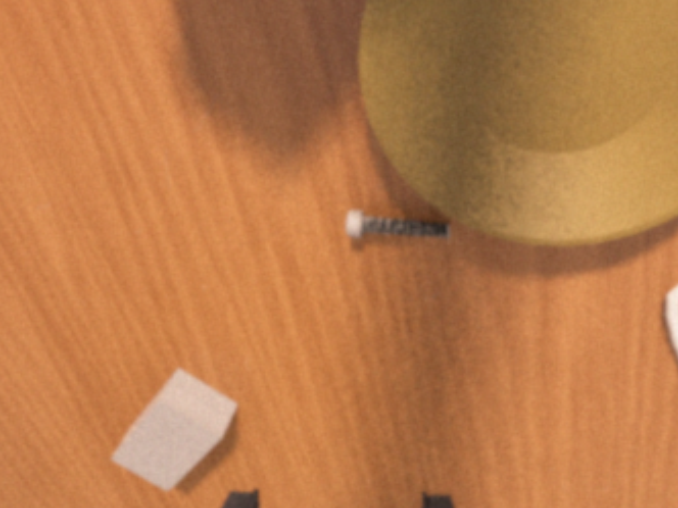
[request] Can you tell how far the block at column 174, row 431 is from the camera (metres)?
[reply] 0.4m, roughly.
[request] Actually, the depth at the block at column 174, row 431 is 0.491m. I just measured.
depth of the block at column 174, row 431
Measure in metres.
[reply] From what you told me, 0.491m.
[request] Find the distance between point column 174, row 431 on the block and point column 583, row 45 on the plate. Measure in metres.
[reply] 0.375m
